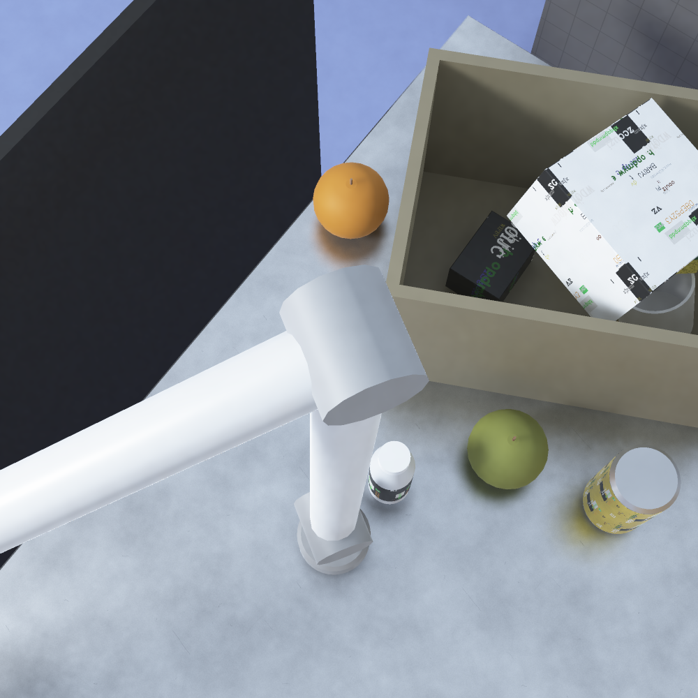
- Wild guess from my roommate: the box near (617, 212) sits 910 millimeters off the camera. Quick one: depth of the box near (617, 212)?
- 909 millimeters.
